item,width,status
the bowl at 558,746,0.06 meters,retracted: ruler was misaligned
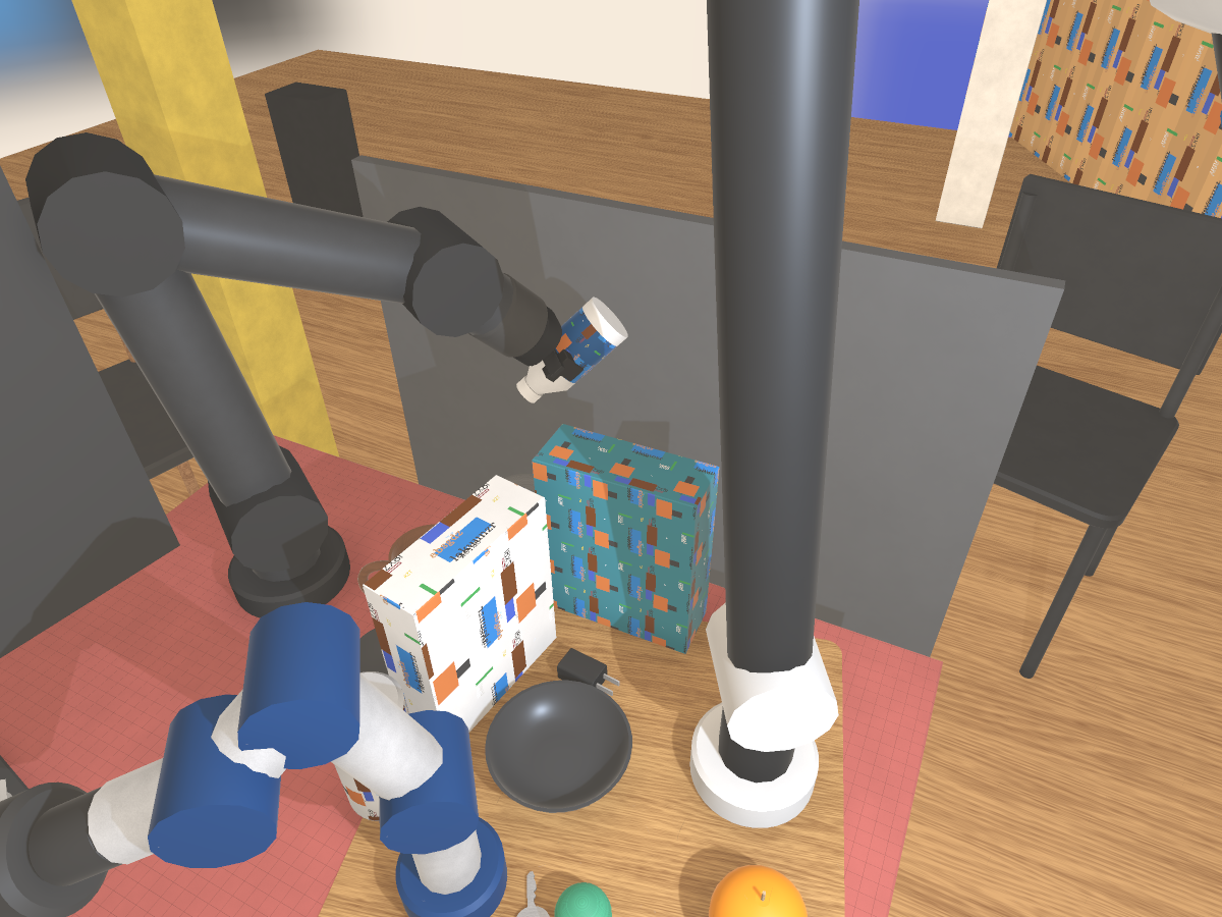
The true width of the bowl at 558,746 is 0.13 meters.
